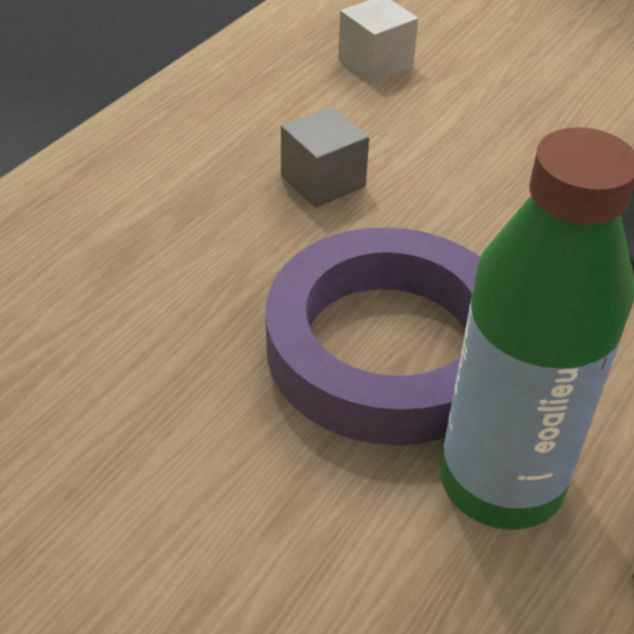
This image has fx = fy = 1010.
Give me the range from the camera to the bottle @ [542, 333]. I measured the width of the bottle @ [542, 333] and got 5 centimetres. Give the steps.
True span = 5.0 cm (as stated)
Endpoints: (471, 303), (616, 352)
Span in pixels = √((616 − 471)² + (352 − 303)²) = 153 px
Depth = focal length × true span ÷ span in pixels = 1010 × 5.0 ÷ 153 = 33.0 cm
